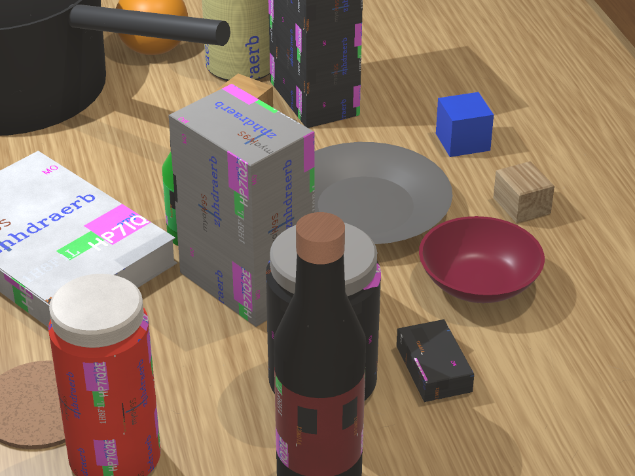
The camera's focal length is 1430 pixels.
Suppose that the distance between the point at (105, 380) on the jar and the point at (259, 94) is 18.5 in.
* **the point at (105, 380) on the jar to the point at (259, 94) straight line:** 18.5 in
